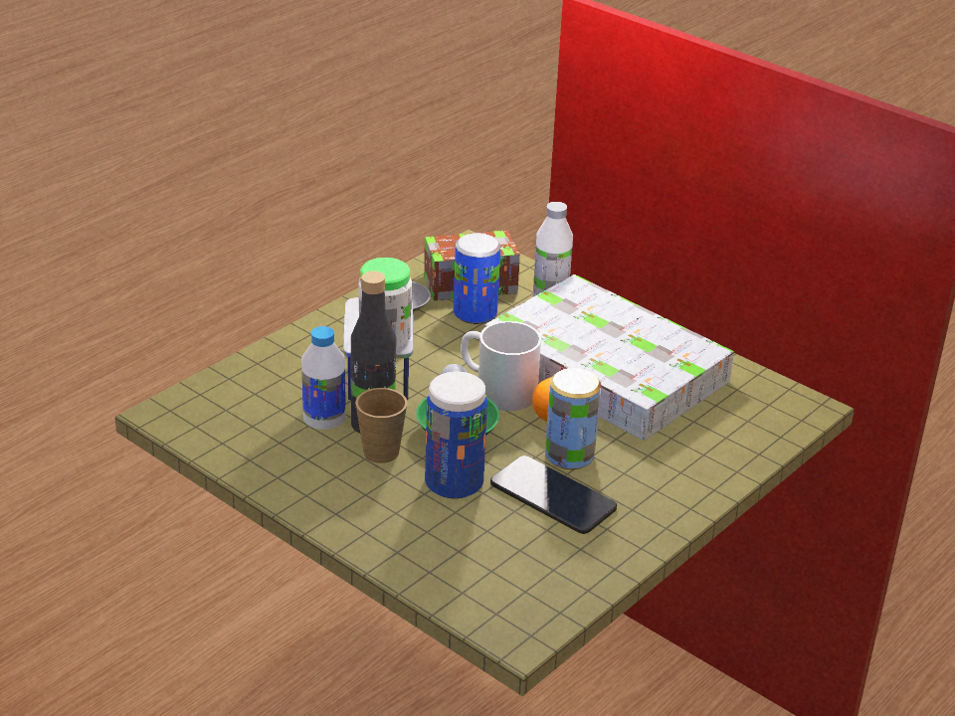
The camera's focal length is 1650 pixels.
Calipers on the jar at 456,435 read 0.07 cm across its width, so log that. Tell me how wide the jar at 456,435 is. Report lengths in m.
About 0.07 m, going by the photo. Is 0.07 cm a typo?

